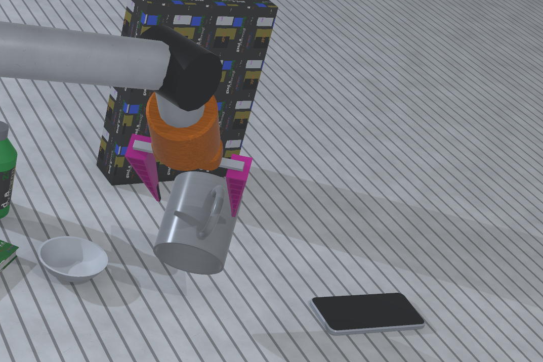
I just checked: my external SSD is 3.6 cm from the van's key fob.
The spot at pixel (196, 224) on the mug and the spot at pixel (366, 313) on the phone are 28.8 cm apart.
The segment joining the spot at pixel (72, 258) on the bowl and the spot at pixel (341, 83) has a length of 88.1 cm.
